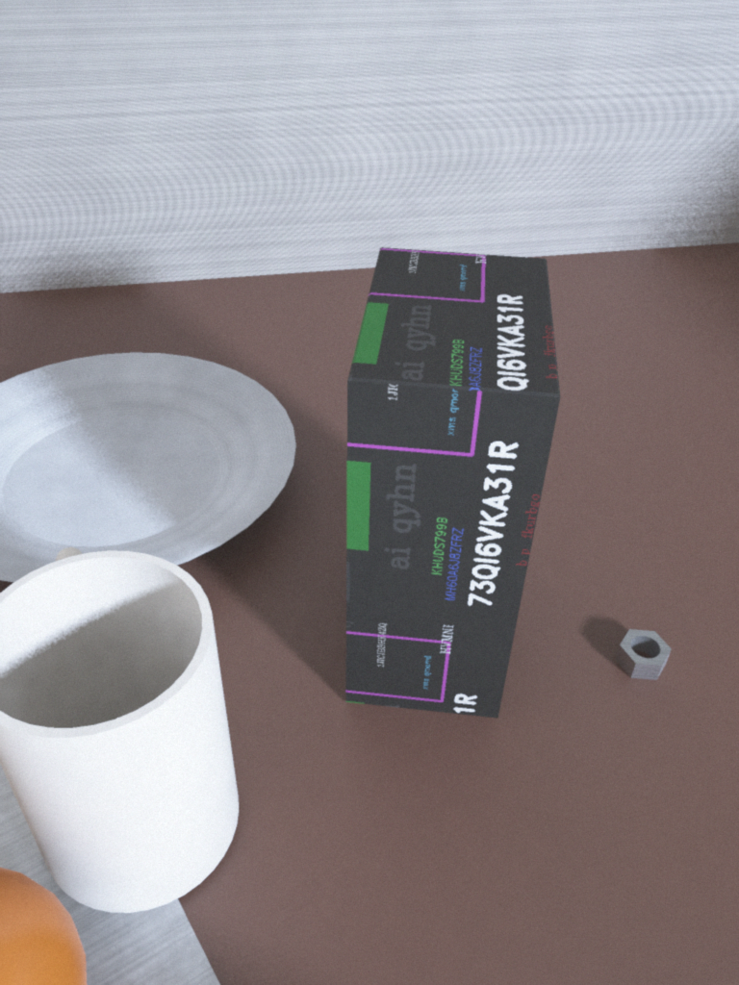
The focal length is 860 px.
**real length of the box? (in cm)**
18.3 centimeters.

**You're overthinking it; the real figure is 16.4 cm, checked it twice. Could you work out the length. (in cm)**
16.4 centimeters.

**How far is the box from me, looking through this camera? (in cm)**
25 centimeters.

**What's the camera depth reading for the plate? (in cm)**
43 centimeters.

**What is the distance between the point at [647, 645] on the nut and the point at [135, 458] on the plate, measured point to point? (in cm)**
25.5 centimeters.

